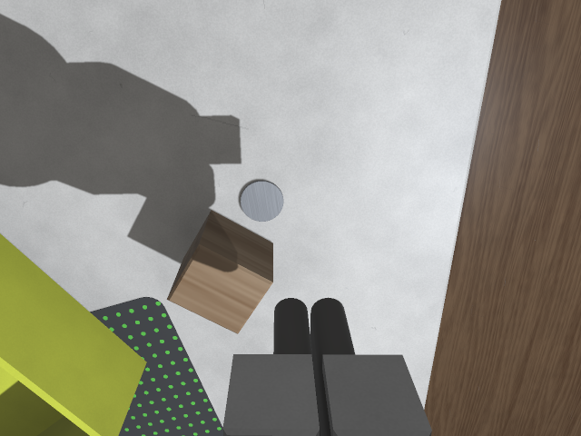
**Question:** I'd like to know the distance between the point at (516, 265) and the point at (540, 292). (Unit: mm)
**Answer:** 110 mm or so.

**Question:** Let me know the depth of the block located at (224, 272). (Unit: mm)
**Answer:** I'd estimate 192 mm.

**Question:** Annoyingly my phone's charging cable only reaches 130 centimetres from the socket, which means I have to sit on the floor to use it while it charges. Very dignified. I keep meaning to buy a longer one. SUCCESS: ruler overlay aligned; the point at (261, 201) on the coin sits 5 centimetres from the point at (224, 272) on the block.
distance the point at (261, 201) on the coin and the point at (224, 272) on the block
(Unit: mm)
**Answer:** It comes to 50 mm.

